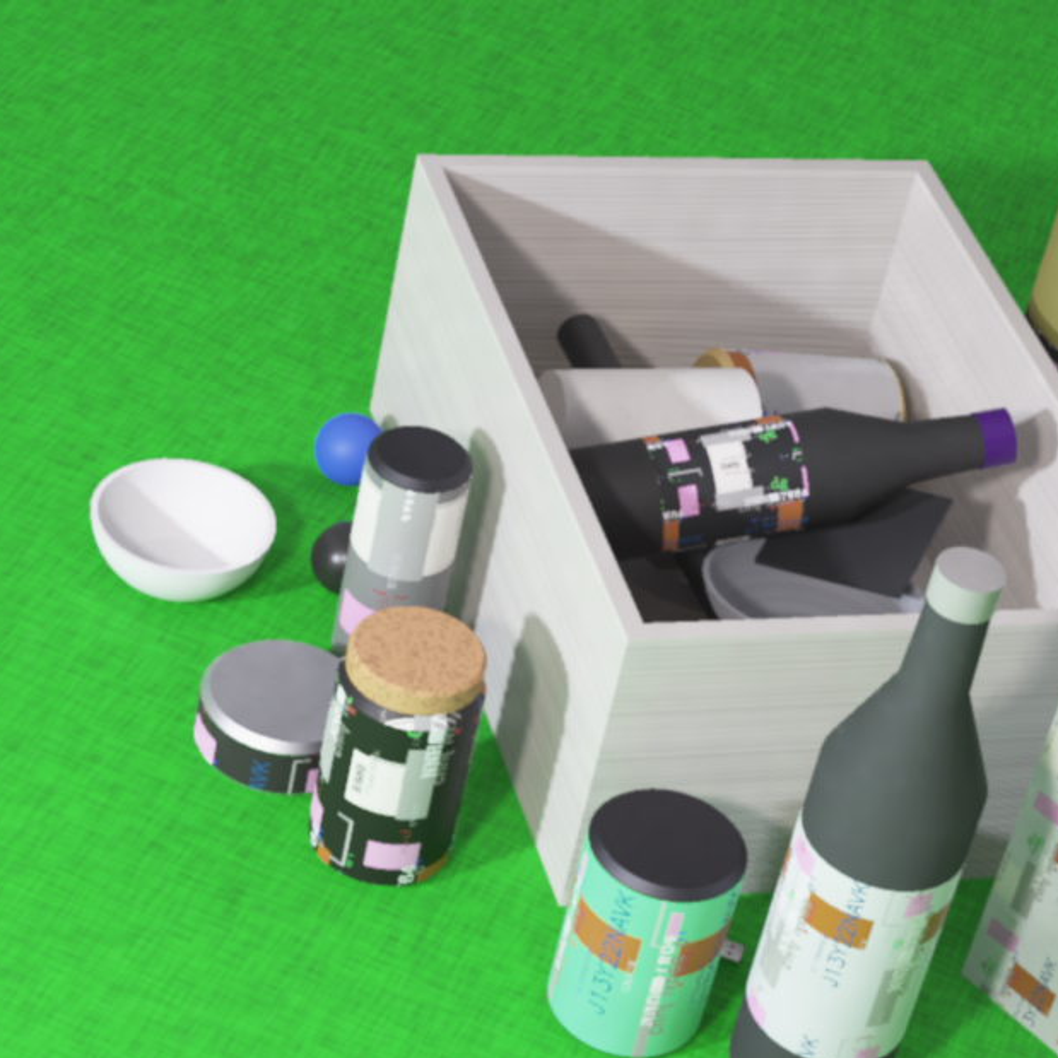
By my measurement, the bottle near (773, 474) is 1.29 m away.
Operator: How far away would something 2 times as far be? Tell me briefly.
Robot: Going by the figure you gave, it's 2.58 m.
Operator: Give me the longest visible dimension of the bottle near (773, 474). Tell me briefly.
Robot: The overall length of the bottle near (773, 474) works out to 0.17 m.
